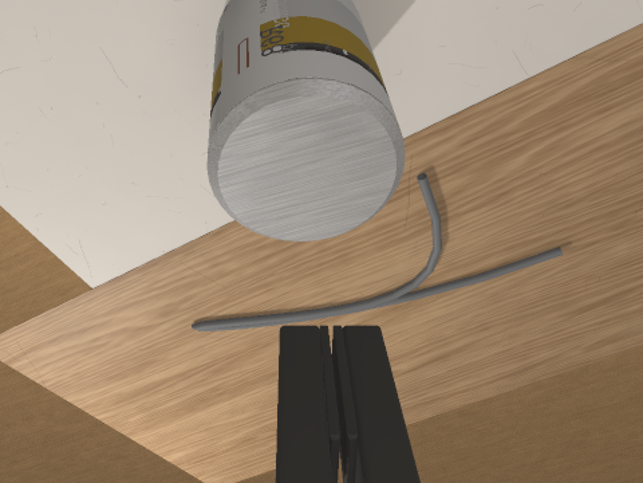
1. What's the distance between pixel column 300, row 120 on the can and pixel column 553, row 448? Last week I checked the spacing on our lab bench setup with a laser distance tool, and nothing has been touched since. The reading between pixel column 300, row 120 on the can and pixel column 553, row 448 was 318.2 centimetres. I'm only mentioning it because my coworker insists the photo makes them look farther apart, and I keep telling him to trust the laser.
318.2 centimetres
